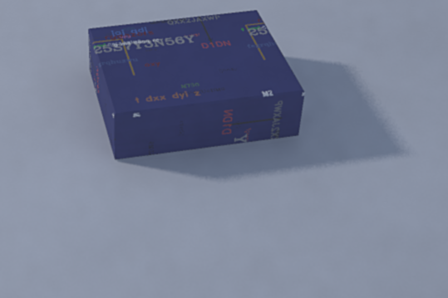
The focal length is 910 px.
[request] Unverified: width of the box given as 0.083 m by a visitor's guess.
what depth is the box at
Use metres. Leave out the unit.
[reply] 0.407
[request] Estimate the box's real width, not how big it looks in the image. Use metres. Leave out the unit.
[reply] 0.091
